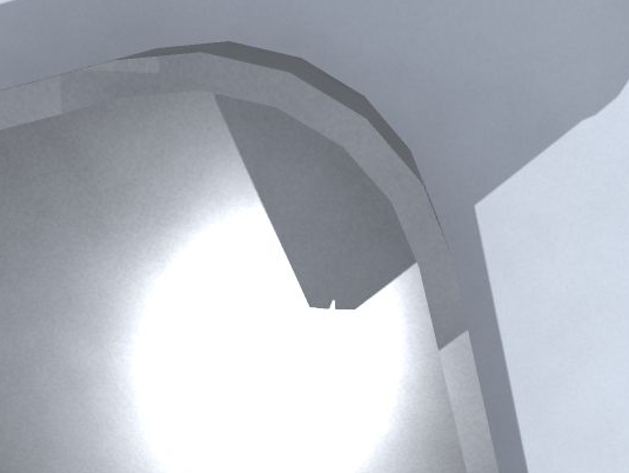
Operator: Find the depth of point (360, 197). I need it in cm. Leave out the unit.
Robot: 15.1
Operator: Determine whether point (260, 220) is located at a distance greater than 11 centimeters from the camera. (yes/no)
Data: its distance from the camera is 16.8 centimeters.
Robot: Yes.
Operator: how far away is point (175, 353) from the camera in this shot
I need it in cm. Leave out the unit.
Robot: 18.1
